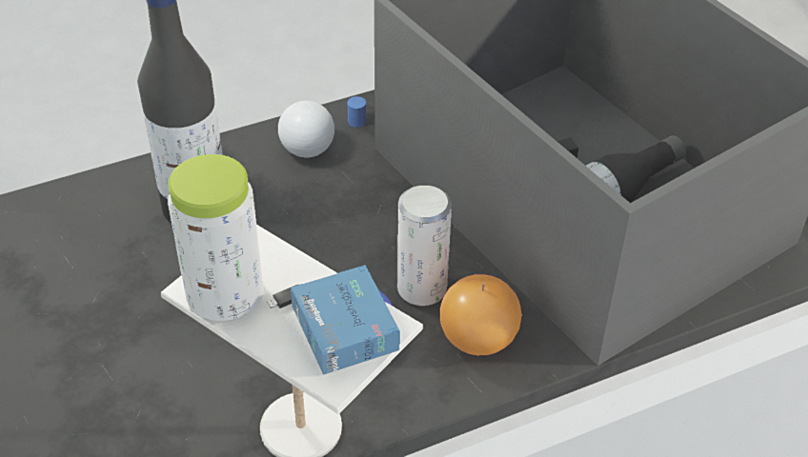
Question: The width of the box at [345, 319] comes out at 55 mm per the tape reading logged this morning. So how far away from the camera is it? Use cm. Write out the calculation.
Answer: Physical size ≈ 5.5 cm (as stated)
Endpoints: (304, 332), (386, 305)
Size in pixels = √((386 - 304)² + (332 - 305)²) = 86 px
Focal length ≈ 1180 px
Depth = focal length × physical size / size in pixels = 1180 × 5.5 / 86 = 75.5 cm
